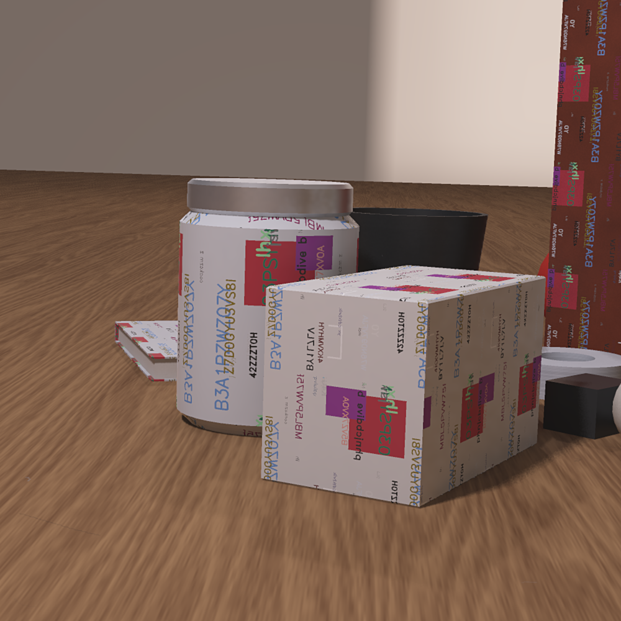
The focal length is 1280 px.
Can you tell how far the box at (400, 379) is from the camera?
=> about 47.4cm
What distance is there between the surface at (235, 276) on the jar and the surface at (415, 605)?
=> about 23.2cm
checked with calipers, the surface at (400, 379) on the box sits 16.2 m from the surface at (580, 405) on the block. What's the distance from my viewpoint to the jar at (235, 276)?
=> about 57.2cm
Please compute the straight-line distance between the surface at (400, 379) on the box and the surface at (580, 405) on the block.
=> I think there's been a mix-up: it looks like 16.2cm, not 16.2 m.
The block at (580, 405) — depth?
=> about 60.4cm
